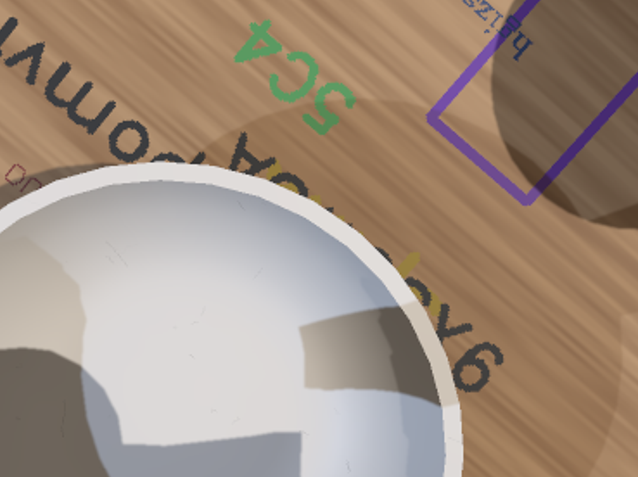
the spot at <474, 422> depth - 18.1 cm.
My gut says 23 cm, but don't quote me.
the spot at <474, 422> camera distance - 18.1 cm.
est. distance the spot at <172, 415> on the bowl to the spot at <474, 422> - 6 cm.
